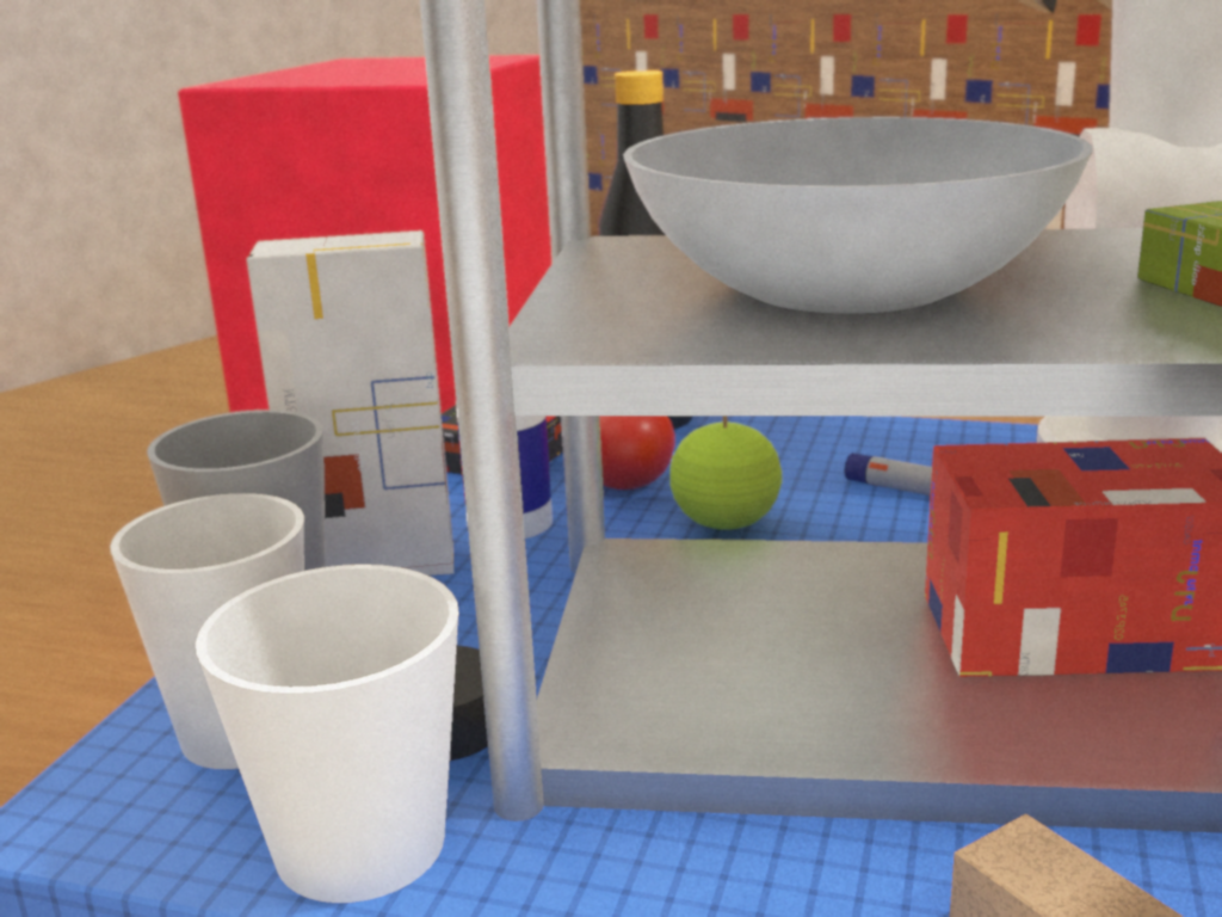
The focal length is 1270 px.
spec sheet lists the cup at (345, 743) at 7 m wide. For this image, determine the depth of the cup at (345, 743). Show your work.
7 m can't be right, so I'll go by the picture.
Real span: about 7.5 cm
Edges: (239, 770), (452, 691)
Apparent span = sqrt((452 - 239)^2 + (770 - 691)^2) = 227 px
Depth = focal length * real span / apparent span = 1270 * 7.5 / 227 = 42.0 cm
